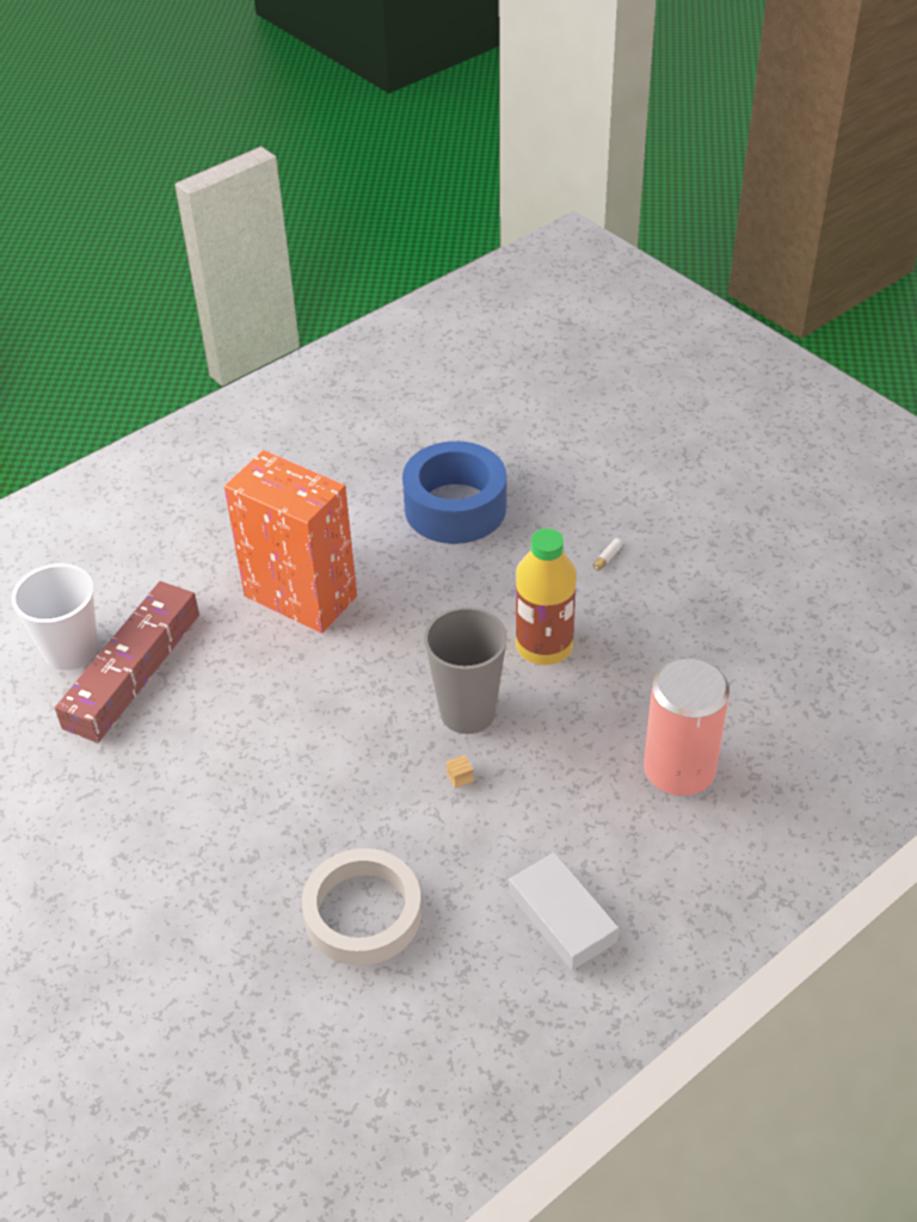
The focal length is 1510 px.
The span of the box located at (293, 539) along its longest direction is 0.17 metres.
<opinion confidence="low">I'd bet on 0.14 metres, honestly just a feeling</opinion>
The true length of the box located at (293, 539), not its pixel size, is 0.17 metres.
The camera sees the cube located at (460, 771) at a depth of 1.37 metres.
